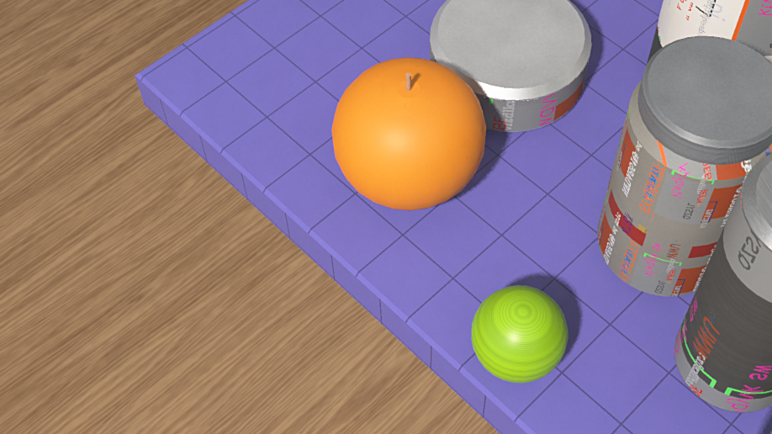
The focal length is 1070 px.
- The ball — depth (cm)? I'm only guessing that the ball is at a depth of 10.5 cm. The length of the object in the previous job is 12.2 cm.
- Approx. 45.5 centimeters
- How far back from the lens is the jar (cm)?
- Approx. 42.6 centimeters
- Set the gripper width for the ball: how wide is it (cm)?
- Approx. 4.1 centimeters
